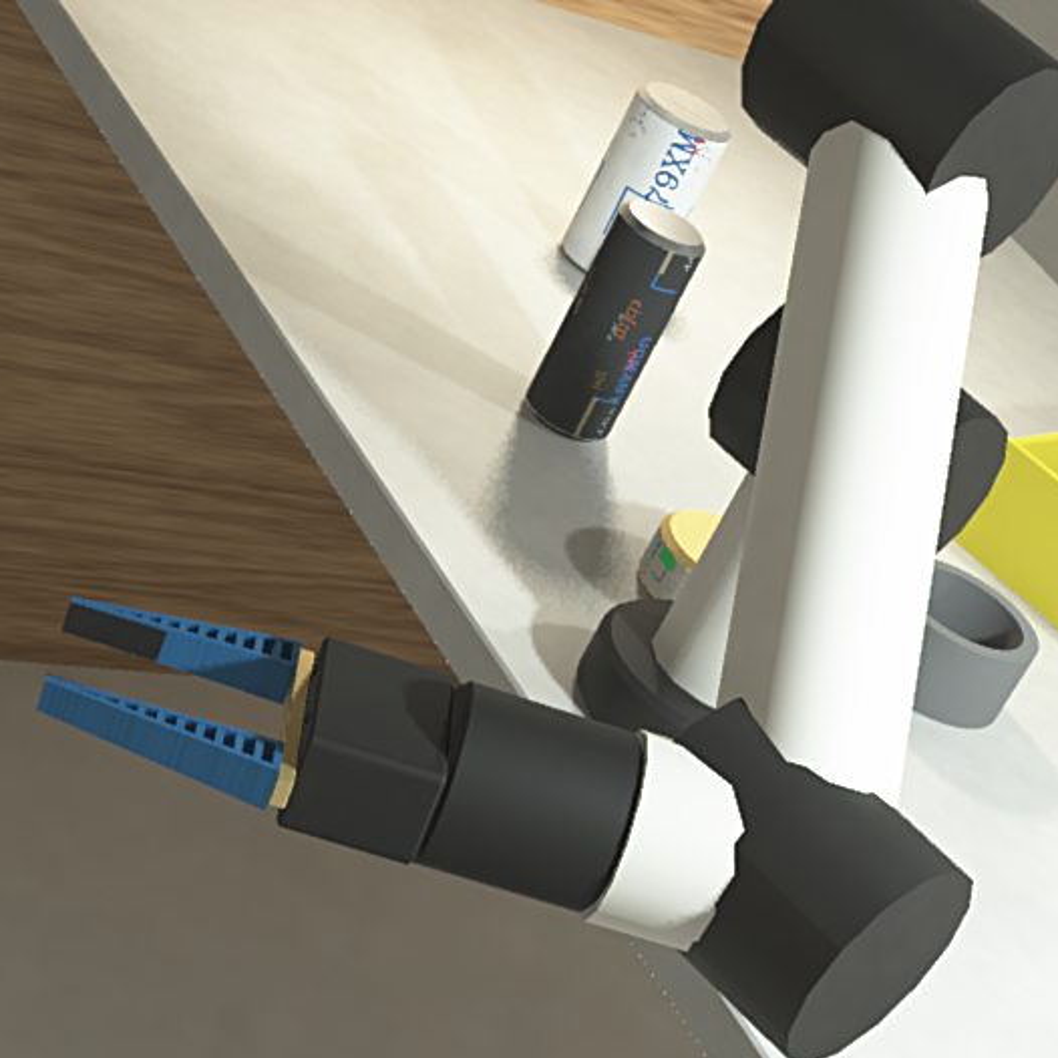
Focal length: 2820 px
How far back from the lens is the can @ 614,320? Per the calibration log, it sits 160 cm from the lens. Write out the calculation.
Depth: about 160.0 cm (given)
No estimate is needed, so the answer is 160.0 cm.
